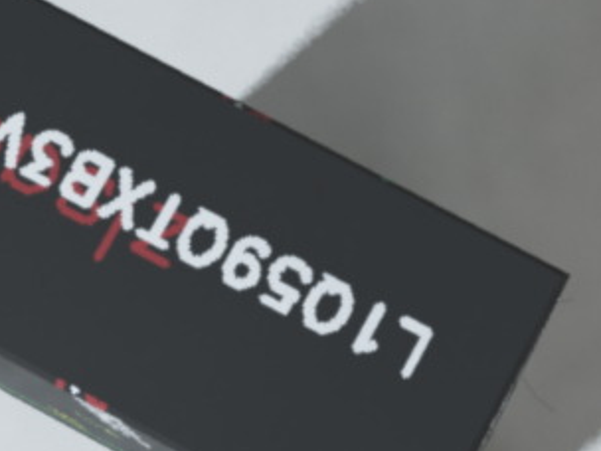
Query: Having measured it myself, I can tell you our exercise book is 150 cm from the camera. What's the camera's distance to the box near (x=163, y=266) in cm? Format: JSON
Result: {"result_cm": 21.4}
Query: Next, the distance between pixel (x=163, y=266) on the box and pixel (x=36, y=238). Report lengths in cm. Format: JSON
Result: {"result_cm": 1.5}
